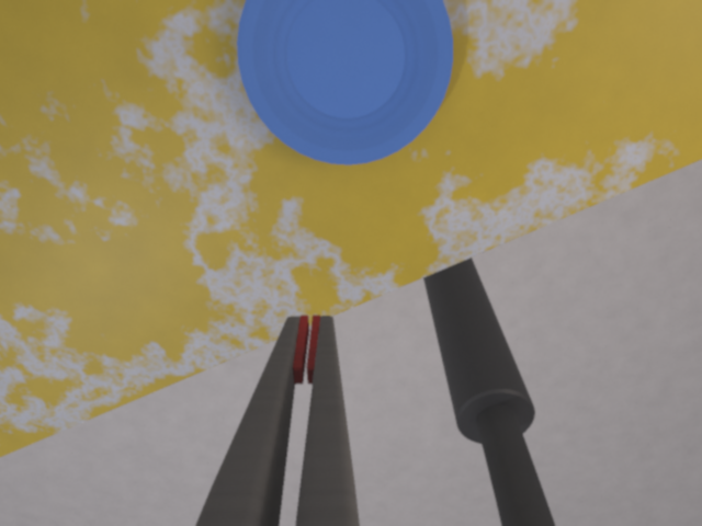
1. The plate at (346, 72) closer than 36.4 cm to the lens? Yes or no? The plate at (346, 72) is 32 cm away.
yes
